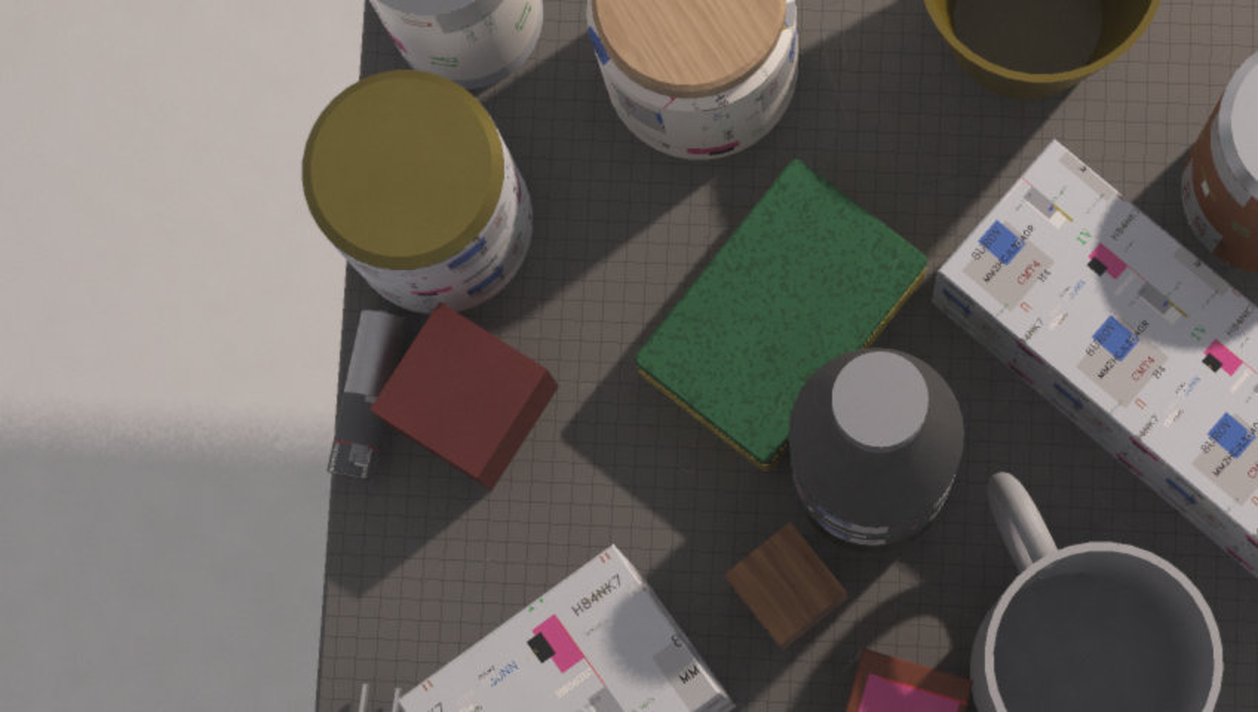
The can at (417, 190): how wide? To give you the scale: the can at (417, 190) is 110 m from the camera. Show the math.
110 m can't be right, so I'll go by the picture.
Distance ≈ 107.1 cm
Edges: (328, 238), (506, 149)
Span in the image = √((506 - 328)² + (238 - 149)²) = 199 px
Focal length ≈ 2970 px
Physical span = distance · span in the image / focal length = 107.1 · 199 / 2970 = 7.2 cm
